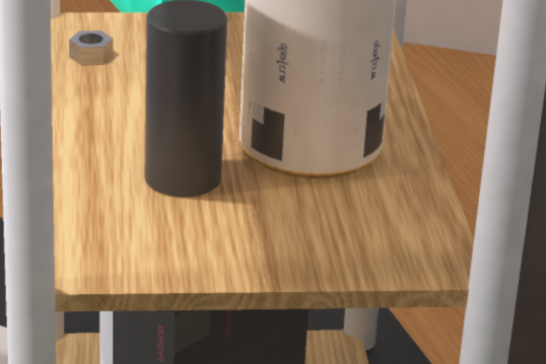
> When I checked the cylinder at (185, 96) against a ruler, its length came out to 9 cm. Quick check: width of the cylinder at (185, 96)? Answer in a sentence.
Measured across, the cylinder at (185, 96) comes to 4 cm.
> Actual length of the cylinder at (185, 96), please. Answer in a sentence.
The longest visible dimension of the cylinder at (185, 96) is 9 cm.
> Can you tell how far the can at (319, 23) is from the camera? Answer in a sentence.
The can at (319, 23) has a depth from the camera of 78 cm.
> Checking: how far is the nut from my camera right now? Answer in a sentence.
The distance between the lens and the nut is 92 cm.
